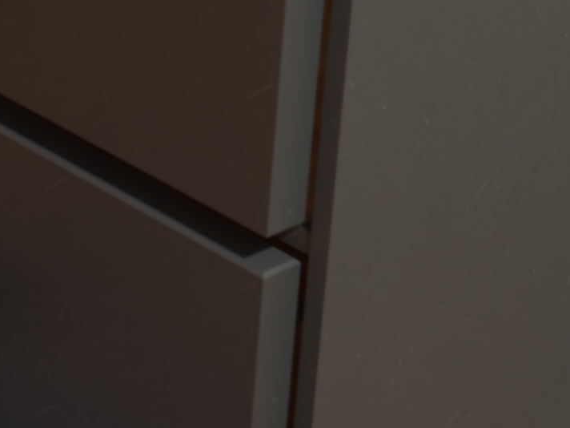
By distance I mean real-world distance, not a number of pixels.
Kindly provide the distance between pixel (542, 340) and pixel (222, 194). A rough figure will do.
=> Roughly 12 centimetres in a straight line.
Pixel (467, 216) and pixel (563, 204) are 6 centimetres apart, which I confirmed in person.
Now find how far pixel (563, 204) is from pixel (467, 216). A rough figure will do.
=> Using the given value, 6 centimetres.
